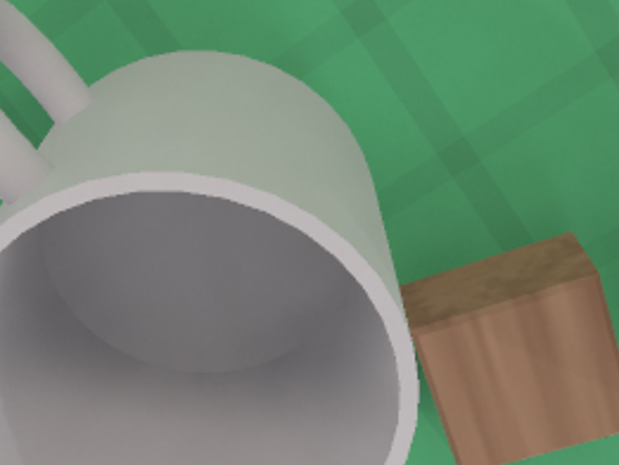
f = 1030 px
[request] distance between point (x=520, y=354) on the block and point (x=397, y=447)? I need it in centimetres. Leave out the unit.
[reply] 6.3
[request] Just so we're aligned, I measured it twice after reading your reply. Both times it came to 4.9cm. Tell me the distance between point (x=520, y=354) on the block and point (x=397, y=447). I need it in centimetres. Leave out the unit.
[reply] 4.9
